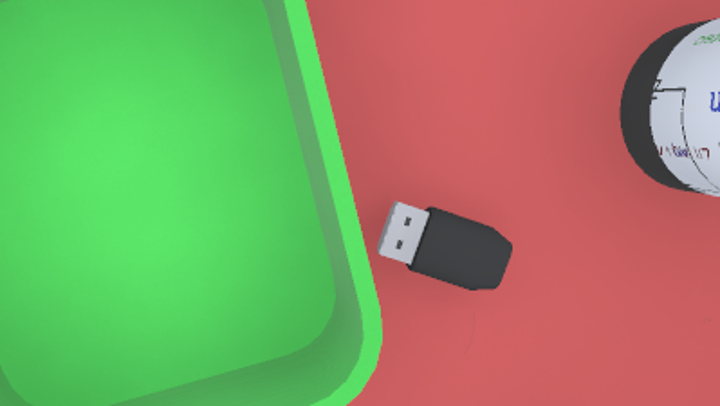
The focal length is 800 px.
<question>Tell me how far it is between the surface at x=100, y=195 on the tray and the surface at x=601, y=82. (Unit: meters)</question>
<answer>0.132 m.</answer>
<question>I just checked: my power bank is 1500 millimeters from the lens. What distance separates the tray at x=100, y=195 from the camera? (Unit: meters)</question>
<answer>0.193 m.</answer>
